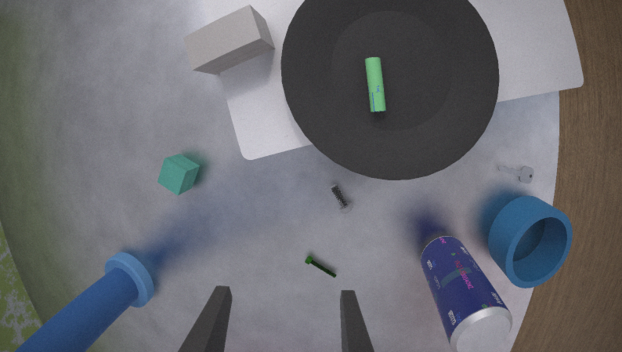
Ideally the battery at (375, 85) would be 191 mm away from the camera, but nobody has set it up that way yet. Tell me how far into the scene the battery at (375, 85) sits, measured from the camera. Depth: 246 mm.
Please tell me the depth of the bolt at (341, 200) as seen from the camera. Approximately 286 mm.
